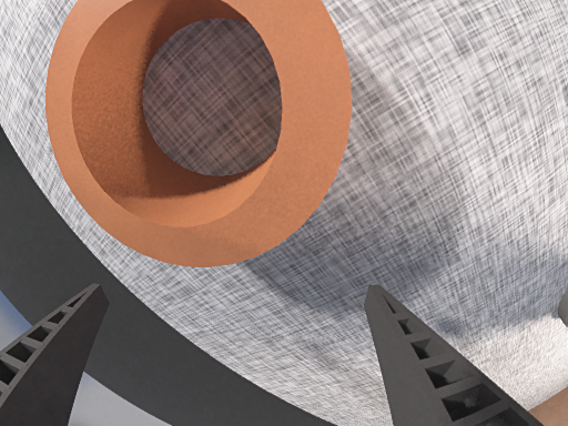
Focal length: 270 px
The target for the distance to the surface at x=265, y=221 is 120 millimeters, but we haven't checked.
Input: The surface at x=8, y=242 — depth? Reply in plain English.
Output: 1489 millimeters or so.
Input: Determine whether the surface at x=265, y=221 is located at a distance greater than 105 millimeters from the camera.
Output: No.
